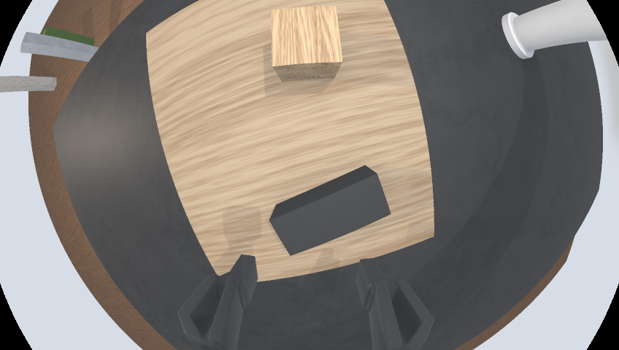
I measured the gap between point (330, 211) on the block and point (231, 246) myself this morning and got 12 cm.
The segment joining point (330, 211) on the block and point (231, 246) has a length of 12 cm.
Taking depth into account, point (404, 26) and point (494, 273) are 39.1 cm apart.
